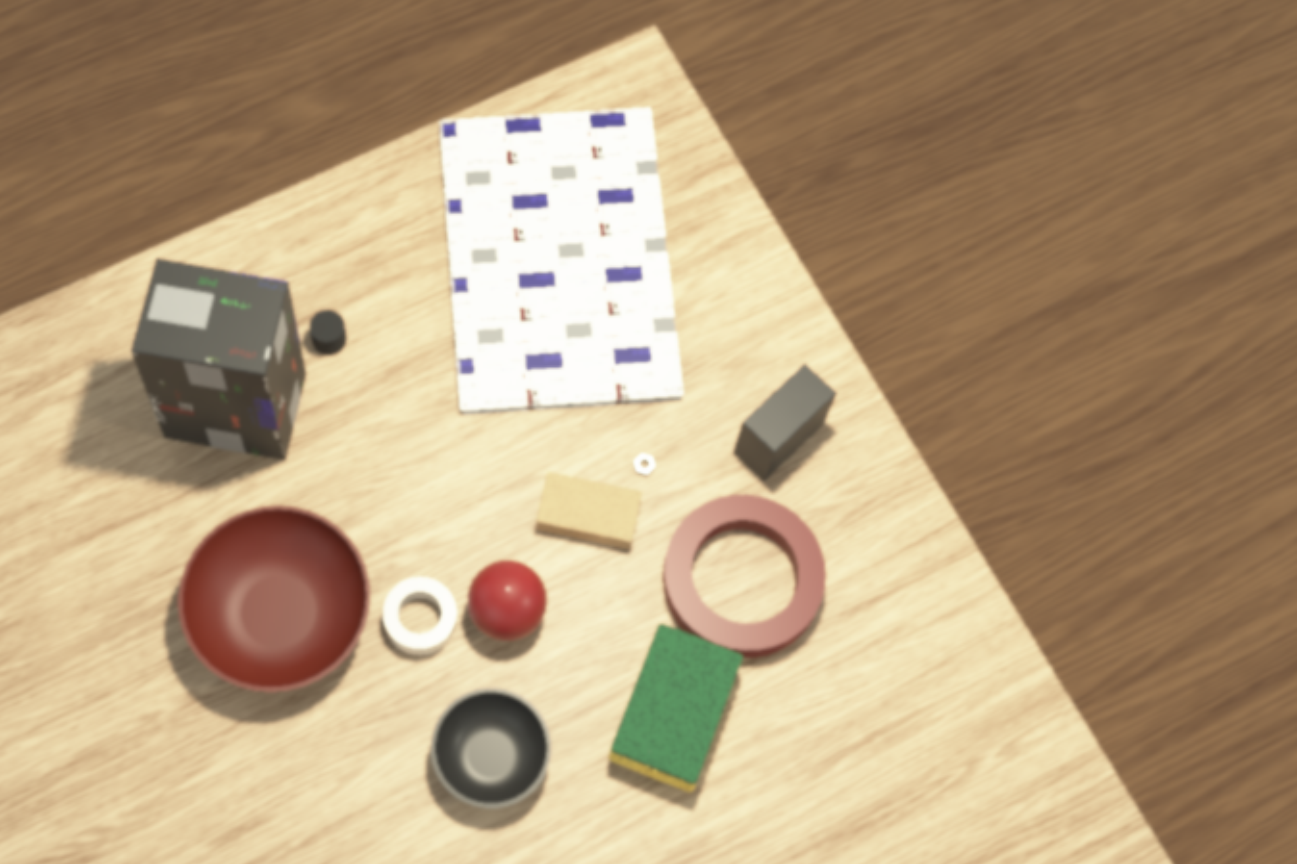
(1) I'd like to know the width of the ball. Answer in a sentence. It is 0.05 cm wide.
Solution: That 0.05 cm doesn't fit this picture. I'd estimate 0.05 m.
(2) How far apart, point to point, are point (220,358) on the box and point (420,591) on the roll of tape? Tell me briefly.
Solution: 0.23 m or so.
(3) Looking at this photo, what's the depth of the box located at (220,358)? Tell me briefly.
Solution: About 1.47 m from the camera.
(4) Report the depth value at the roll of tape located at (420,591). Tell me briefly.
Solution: 1.56 m or so.
